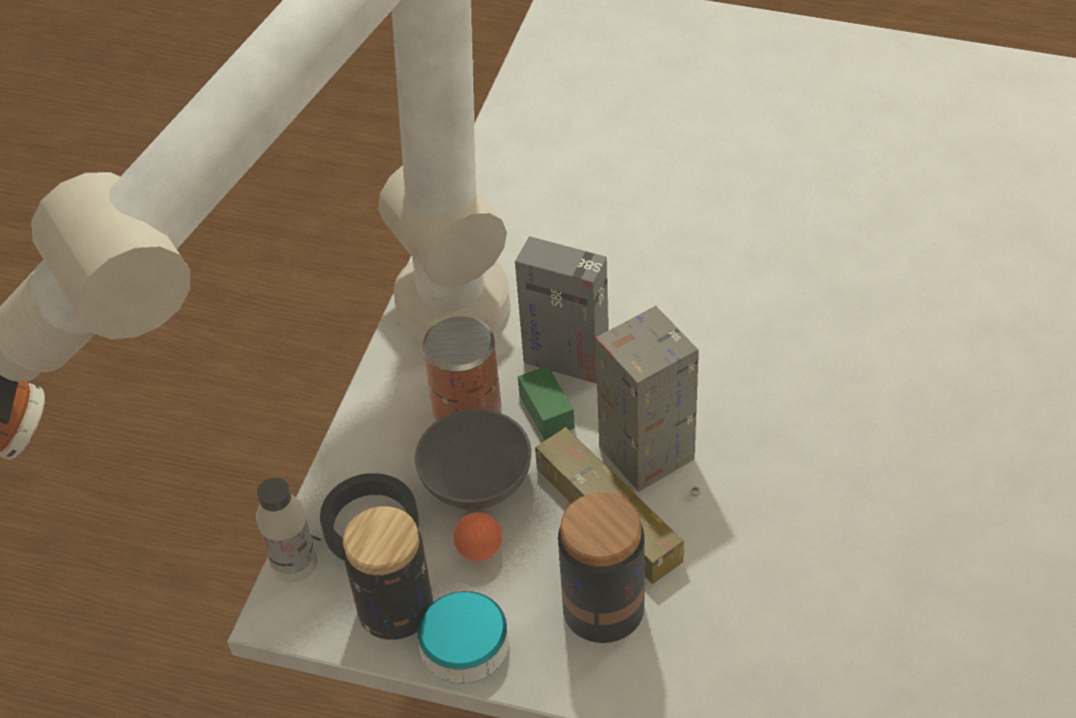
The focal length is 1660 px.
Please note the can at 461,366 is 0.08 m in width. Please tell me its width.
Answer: Measured across, the can at 461,366 comes to 0.08 m.
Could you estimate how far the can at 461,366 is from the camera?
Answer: The distance from the camera to the can at 461,366 is 1.87 m.
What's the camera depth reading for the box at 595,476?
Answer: The scene depth at the box at 595,476 is 1.86 m.
